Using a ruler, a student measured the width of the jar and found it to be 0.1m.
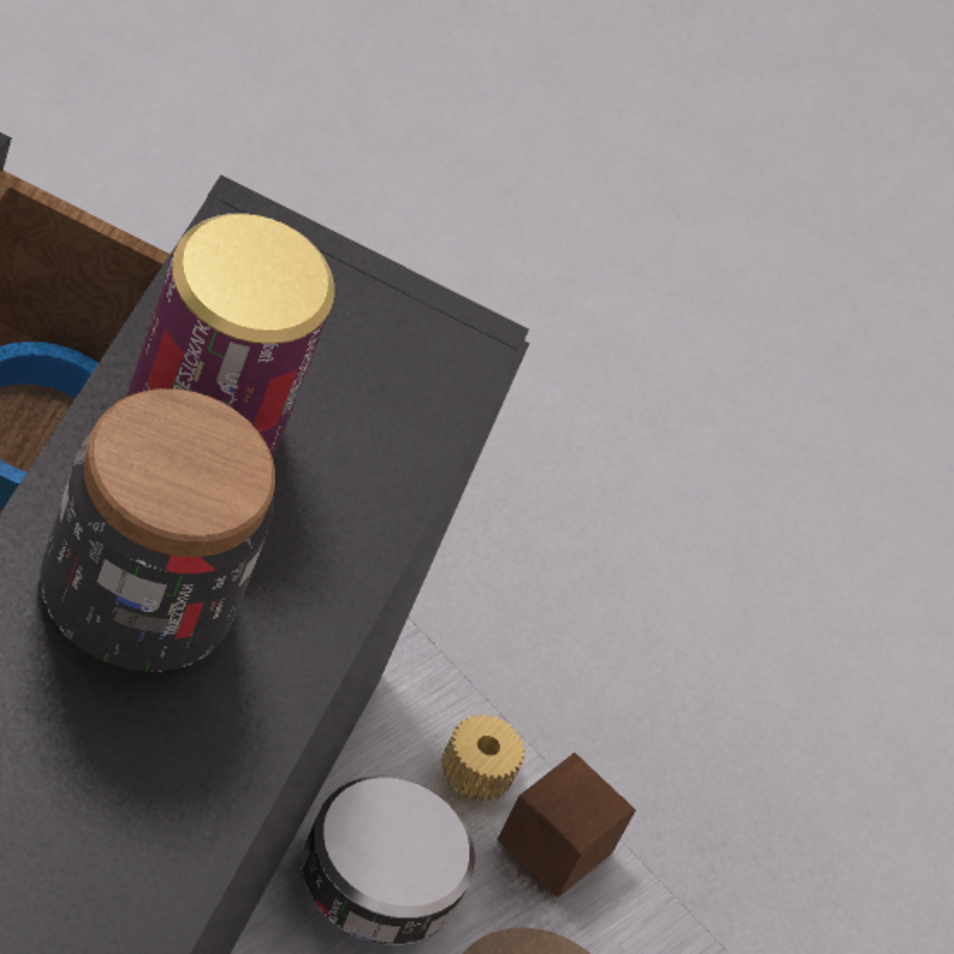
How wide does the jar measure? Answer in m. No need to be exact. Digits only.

0.1

